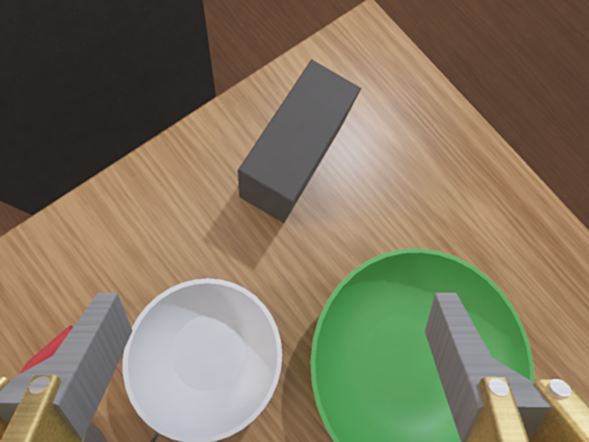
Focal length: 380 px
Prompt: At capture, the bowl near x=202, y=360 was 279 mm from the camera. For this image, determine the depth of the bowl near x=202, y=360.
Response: 279 mm

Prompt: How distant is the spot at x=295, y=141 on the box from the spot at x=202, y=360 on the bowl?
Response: about 172 mm

